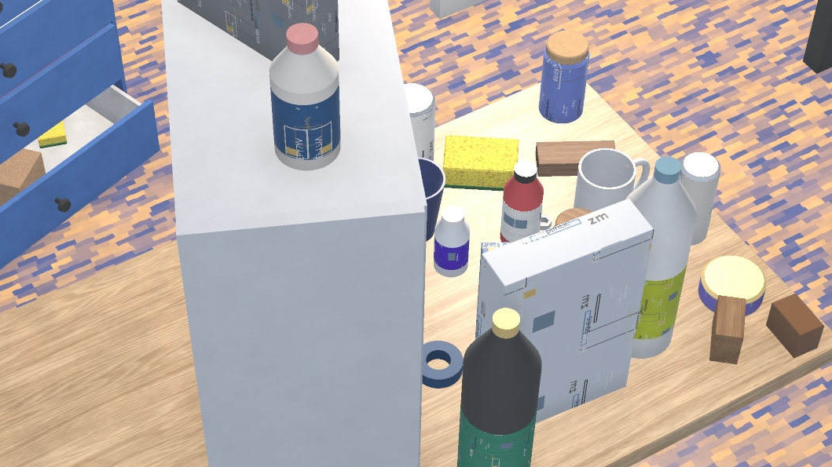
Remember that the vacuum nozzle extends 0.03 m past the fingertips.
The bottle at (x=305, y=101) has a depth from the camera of 1.64 m.
